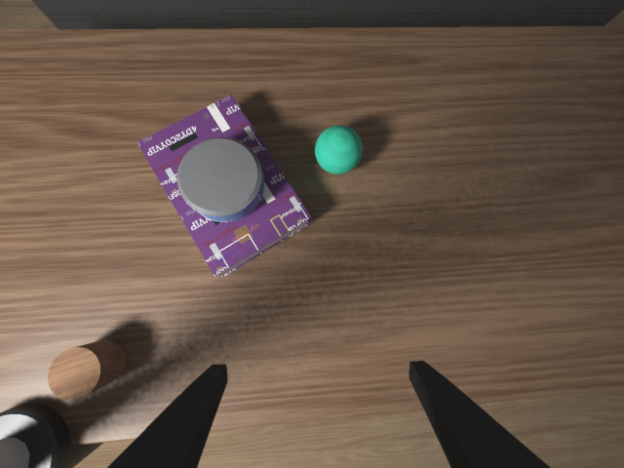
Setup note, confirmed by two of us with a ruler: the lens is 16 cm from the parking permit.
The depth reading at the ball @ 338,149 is 32.4 cm.
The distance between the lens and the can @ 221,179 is 29.2 cm.
